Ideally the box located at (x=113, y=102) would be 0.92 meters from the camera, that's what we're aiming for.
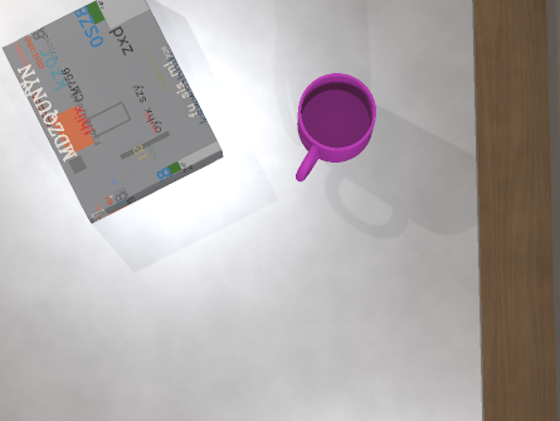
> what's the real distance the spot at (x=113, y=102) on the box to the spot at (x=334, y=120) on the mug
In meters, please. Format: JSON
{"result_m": 0.24}
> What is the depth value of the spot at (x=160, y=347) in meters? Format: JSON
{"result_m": 2.76}
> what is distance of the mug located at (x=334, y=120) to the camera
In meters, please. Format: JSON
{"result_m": 2.79}
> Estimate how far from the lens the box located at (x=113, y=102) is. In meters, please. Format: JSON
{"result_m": 2.73}
